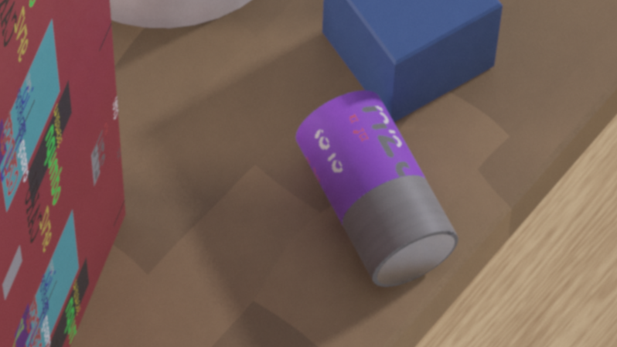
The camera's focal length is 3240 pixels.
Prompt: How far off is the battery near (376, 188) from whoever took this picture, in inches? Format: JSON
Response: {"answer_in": 43.5}

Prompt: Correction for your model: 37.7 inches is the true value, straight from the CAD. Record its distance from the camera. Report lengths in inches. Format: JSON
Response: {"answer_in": 37.7}

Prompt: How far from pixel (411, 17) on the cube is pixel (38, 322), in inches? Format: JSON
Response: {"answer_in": 6}

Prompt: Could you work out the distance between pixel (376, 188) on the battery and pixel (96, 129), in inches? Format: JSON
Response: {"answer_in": 3.8}

